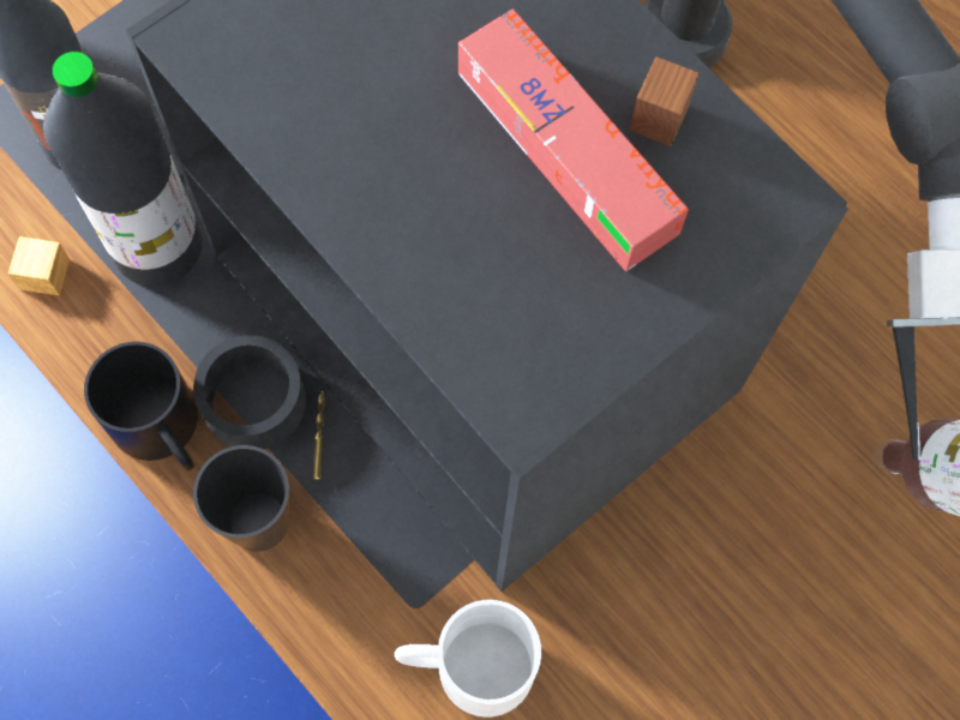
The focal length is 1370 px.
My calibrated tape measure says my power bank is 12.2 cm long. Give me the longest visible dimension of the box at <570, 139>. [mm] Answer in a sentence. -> My estimate is 193 mm.
